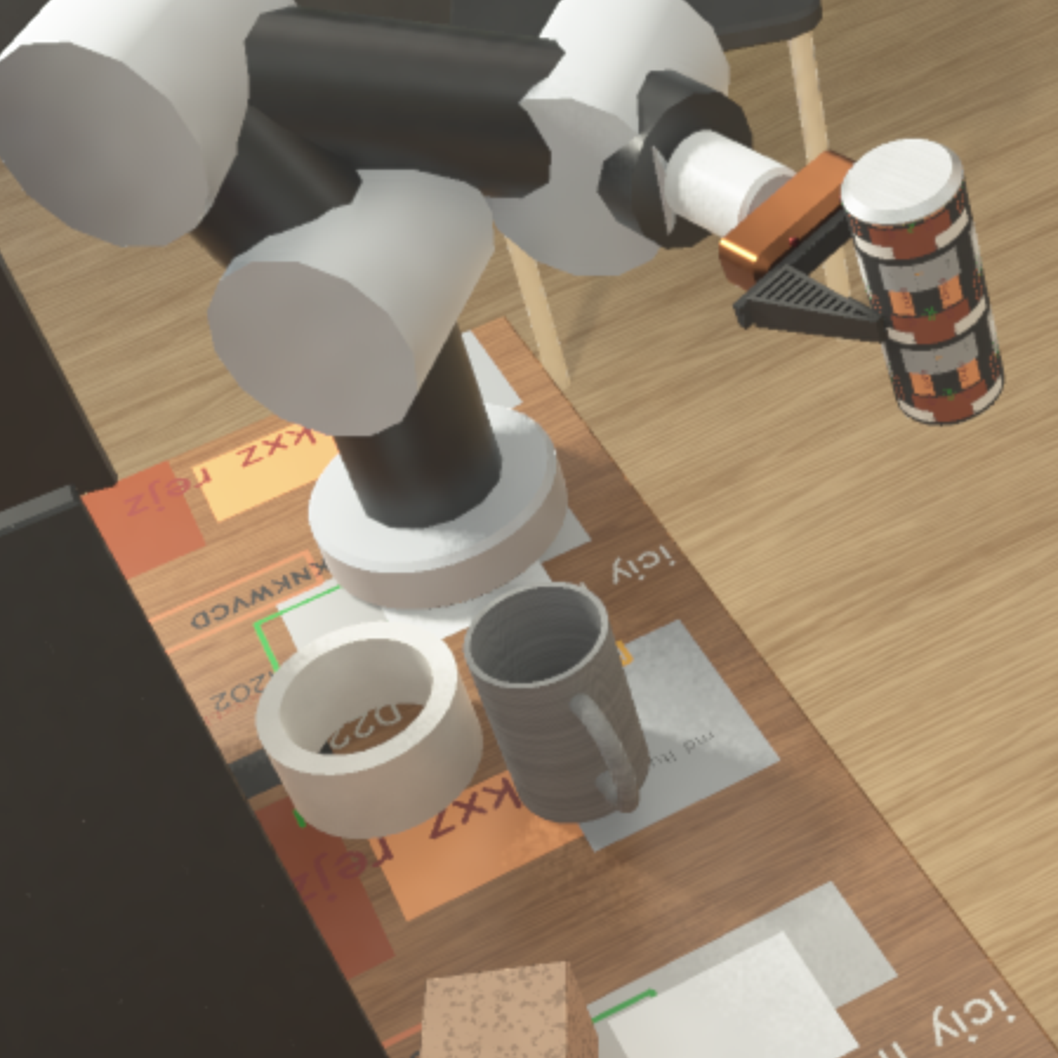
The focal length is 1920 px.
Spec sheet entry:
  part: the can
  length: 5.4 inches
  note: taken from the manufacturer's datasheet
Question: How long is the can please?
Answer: 5.4 inches

